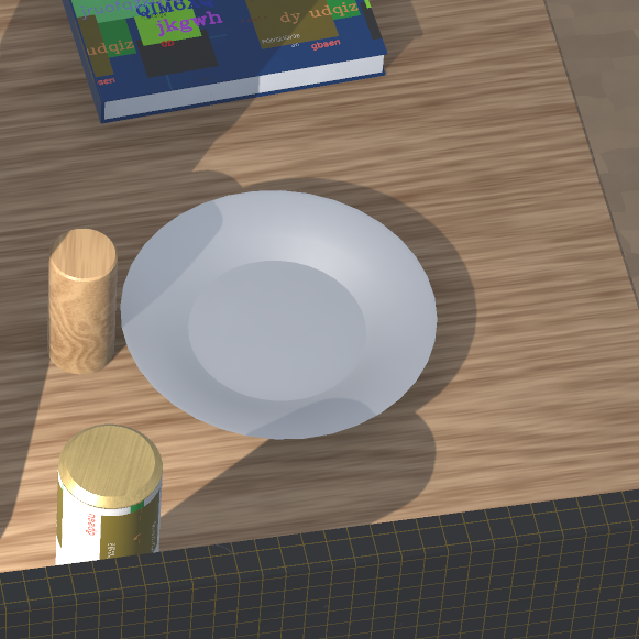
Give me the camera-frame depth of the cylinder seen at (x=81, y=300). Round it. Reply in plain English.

Estimated at 2.8 meters.

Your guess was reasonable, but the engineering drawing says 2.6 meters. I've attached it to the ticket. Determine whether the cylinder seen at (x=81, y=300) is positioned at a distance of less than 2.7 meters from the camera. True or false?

True.

